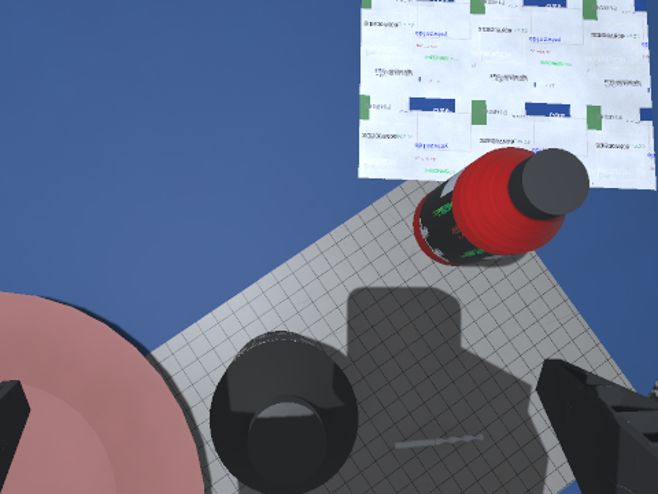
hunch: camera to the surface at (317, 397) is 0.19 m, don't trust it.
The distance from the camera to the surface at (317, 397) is 0.21 m.
